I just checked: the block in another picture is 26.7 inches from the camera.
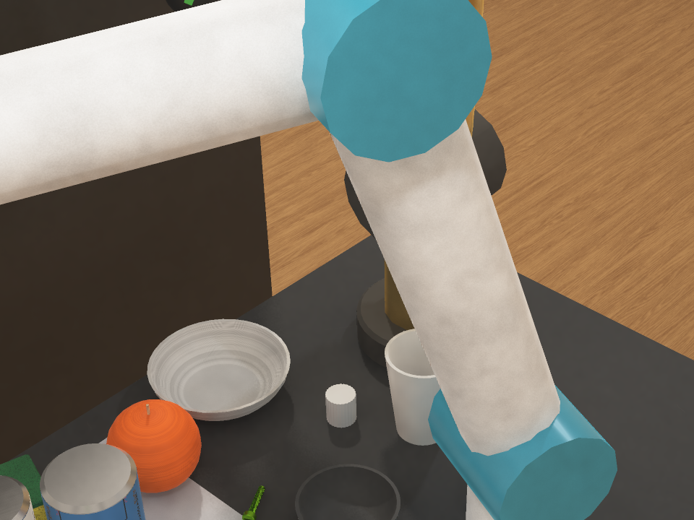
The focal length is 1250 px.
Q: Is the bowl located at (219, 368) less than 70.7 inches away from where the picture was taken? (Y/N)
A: Y.
